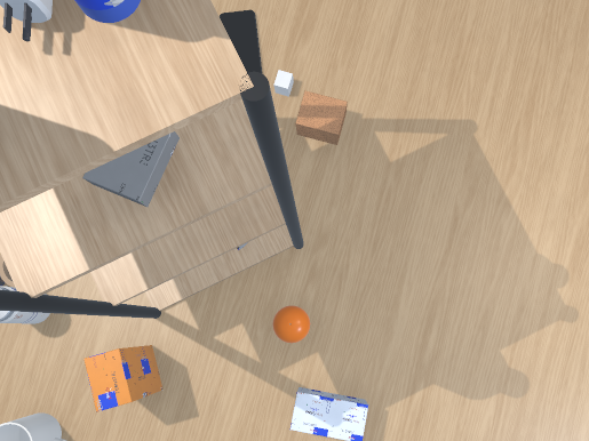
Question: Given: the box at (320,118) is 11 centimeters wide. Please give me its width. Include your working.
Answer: Real span: about 11.0 cm (as stated)
So the width is 11.0 cm.
